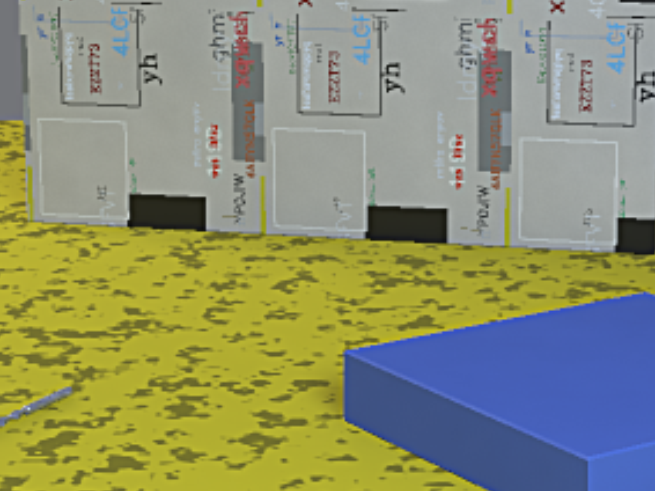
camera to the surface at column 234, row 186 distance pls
1036 mm, roughly.

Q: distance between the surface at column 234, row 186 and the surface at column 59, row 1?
Around 110 mm.

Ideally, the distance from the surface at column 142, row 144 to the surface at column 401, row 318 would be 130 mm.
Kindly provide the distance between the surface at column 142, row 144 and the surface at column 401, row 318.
Approximately 183 mm.

